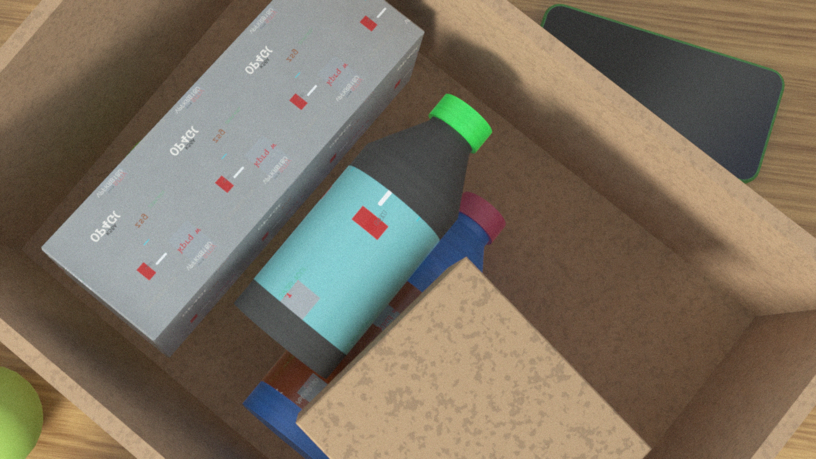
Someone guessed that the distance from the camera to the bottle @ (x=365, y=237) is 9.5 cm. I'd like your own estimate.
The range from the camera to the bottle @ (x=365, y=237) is 49.5 cm.
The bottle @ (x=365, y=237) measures 5.6 cm across.
